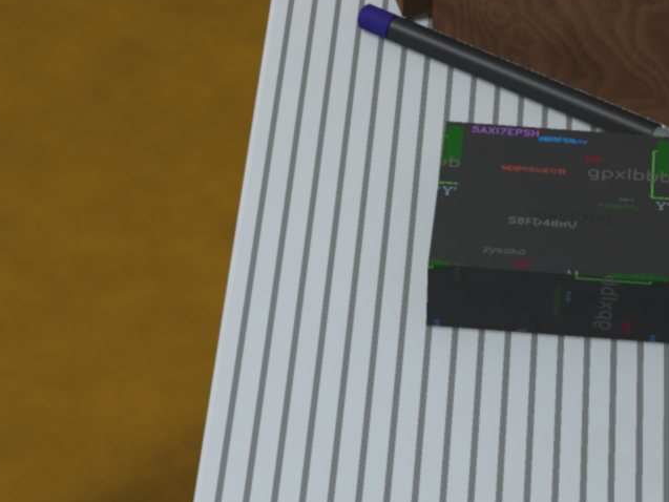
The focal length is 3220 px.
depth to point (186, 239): 219 cm.
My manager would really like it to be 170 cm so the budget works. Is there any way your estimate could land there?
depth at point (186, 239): 219 cm.
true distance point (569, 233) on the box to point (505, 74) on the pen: 11.1 cm.
